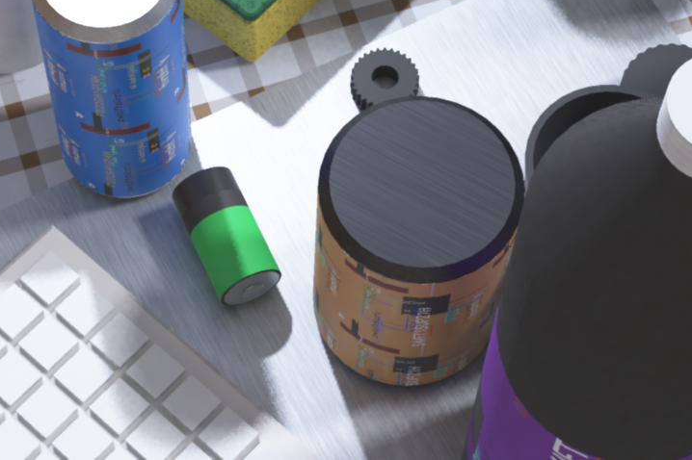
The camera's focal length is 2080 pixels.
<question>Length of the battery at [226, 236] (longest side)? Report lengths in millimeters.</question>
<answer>Approx. 55 mm</answer>
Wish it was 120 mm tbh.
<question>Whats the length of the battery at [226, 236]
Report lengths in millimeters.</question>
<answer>Approx. 55 mm</answer>
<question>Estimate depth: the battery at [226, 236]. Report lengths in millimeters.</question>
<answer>Approx. 810 mm</answer>
